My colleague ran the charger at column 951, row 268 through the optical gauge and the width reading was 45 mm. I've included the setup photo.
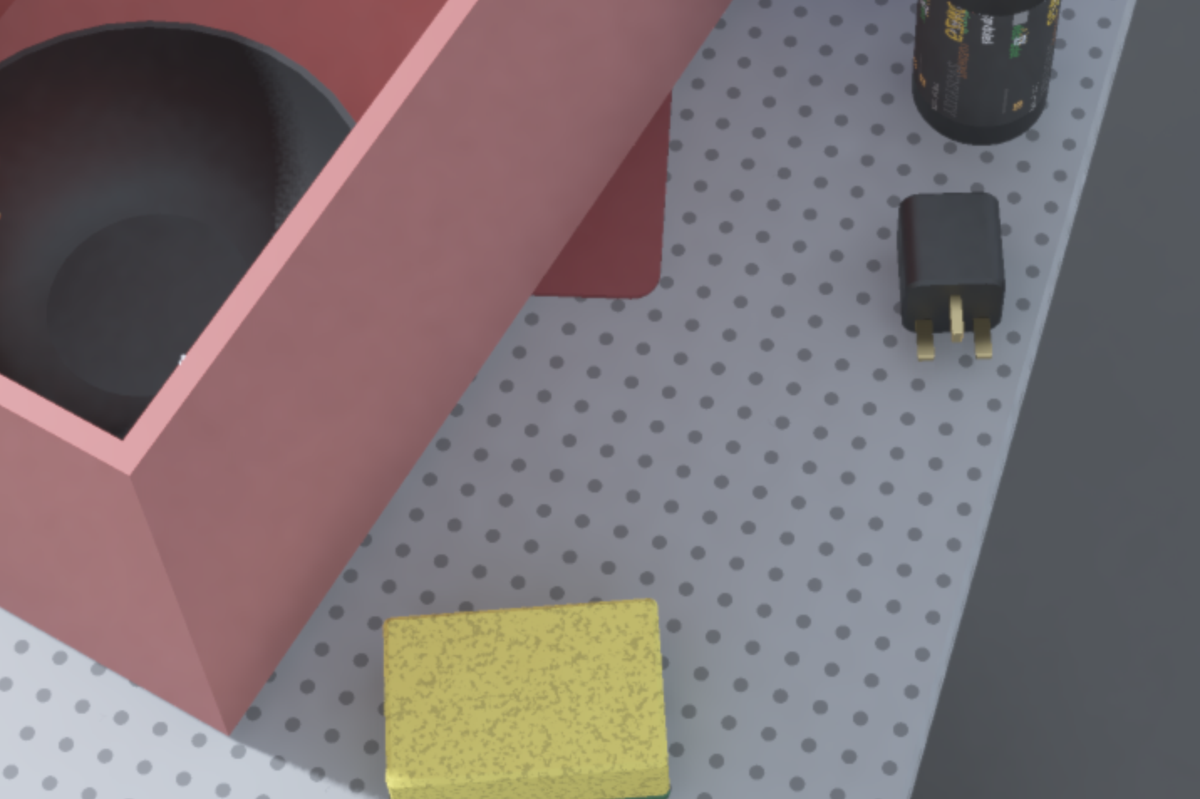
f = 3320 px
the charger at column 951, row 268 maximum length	65 mm
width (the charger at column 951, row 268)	45 mm
